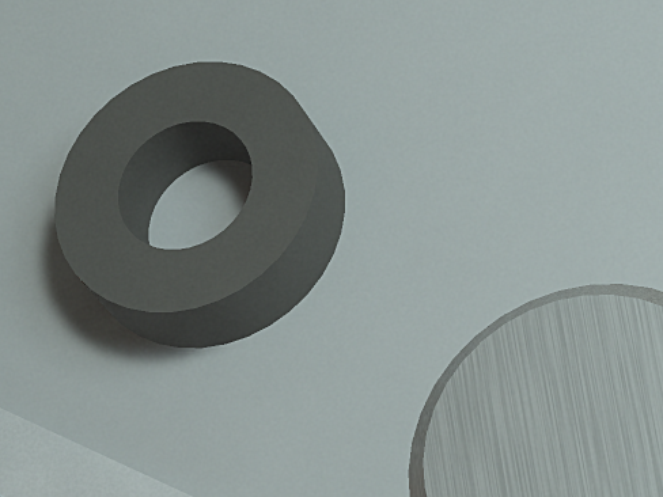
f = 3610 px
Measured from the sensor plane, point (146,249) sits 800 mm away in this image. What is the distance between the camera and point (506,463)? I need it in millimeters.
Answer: 631
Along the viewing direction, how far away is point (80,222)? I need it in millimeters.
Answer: 809
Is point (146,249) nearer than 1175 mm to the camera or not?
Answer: yes
